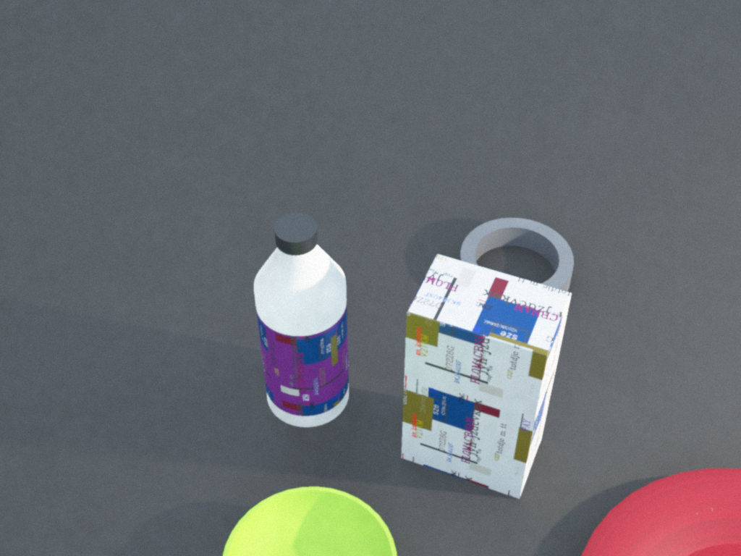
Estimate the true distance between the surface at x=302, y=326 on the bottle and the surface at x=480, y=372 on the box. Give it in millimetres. I get 134 millimeters.
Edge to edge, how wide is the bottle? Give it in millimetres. Around 66 millimeters across.
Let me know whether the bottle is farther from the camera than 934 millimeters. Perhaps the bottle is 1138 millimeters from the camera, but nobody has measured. Nope
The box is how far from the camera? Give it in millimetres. Somewhere near 706 millimeters.
